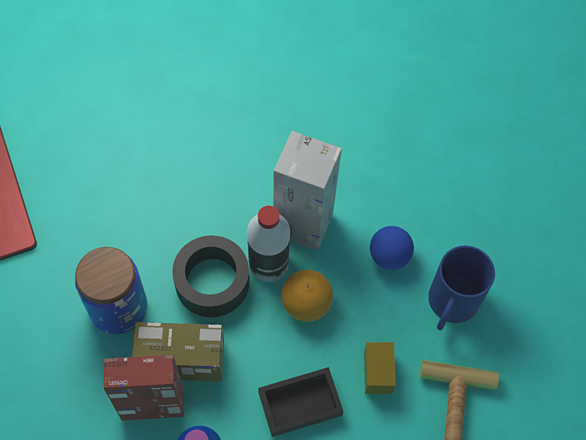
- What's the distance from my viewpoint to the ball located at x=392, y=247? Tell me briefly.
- It's about 146 cm away.
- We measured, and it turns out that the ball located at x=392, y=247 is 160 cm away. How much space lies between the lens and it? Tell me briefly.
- No need to estimate: it's 160 cm.
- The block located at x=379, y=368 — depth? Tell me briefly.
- 154 cm from the camera.
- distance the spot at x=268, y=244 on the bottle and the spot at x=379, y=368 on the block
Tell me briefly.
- I get 26 cm.
